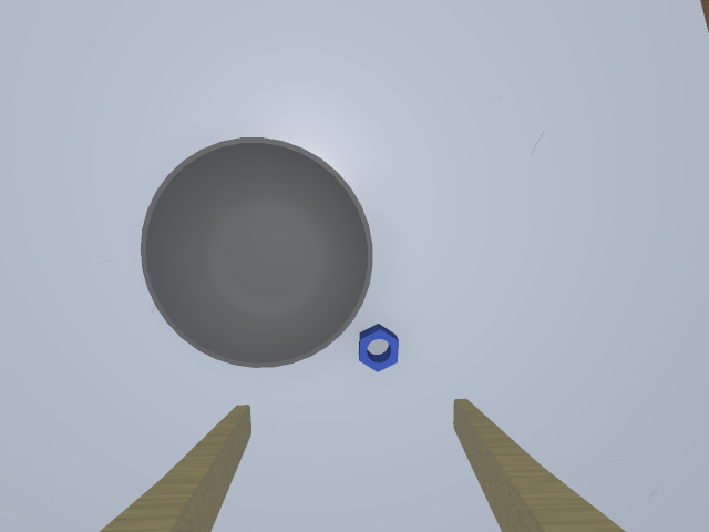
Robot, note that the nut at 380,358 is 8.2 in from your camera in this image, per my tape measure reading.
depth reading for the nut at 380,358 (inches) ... 8.2
